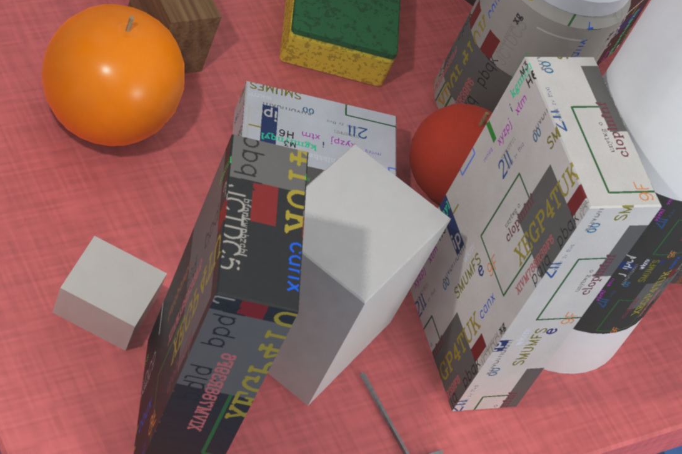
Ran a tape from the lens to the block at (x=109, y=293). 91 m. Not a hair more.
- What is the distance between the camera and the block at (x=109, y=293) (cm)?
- Roughly 90.6cm. The 91 m figure must have the wrong number or unit.
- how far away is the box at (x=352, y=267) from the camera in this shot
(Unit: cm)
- 86.3cm
